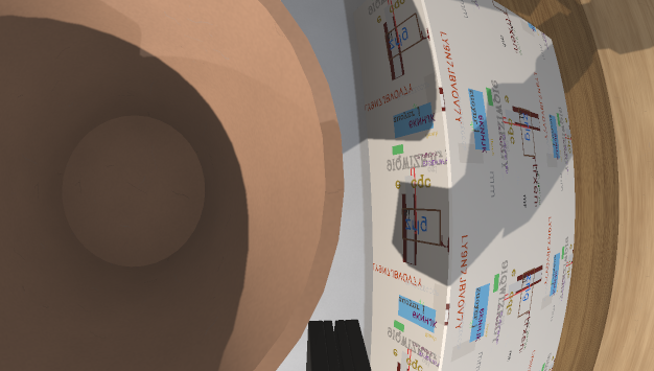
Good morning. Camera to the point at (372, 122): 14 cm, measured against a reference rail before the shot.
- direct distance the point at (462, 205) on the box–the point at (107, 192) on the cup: 12.7 cm
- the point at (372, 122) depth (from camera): 14 cm
